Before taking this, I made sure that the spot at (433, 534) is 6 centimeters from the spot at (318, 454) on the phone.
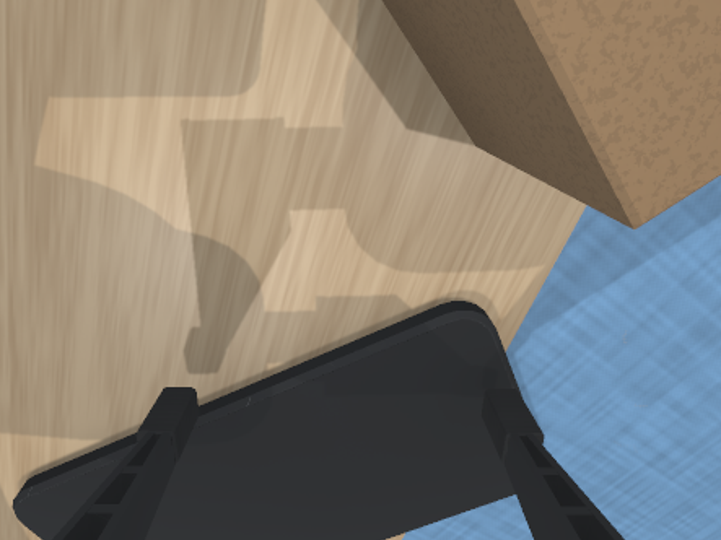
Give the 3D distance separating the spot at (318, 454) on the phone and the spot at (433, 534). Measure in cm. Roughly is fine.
6
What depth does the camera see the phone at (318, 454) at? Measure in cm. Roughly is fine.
11
